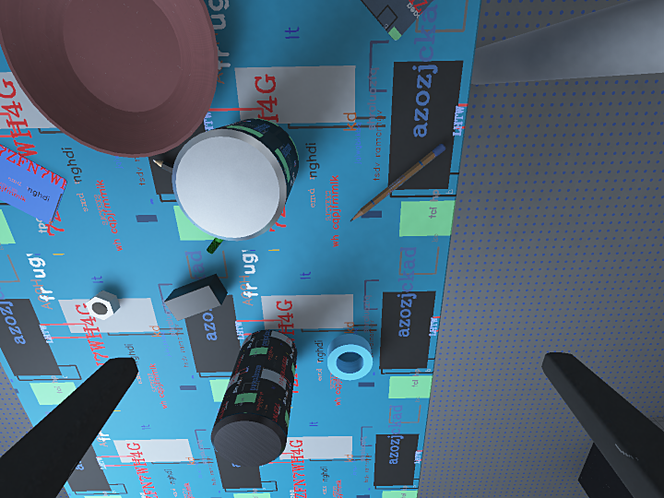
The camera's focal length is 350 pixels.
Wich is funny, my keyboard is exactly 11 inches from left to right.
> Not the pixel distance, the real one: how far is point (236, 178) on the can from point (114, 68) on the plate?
Roughly 6.8 inches.
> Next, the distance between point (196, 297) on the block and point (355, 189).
Just about 7.6 inches.
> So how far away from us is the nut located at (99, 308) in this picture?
Roughly 15.1 inches from the viewpoint.
